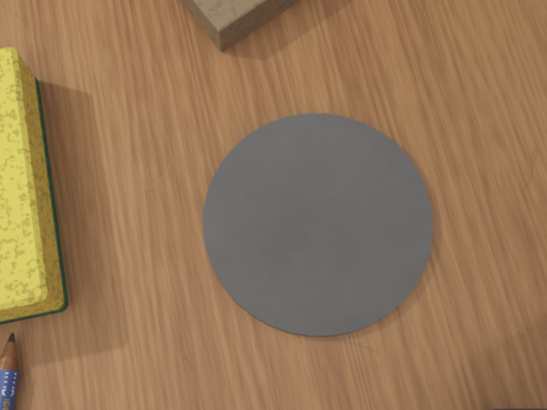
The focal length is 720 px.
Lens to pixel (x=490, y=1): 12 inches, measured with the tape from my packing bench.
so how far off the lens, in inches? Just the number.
12

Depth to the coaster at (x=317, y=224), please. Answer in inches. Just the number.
10.8

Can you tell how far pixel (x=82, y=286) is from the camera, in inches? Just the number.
10.7

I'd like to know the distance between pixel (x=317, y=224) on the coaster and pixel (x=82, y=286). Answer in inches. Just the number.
3.6

